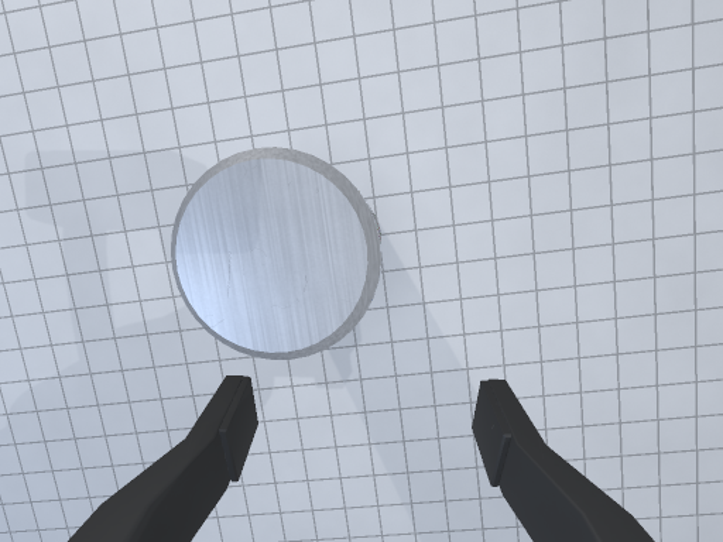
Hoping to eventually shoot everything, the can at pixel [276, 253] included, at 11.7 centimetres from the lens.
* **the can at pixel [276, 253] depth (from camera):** 10.3 centimetres.
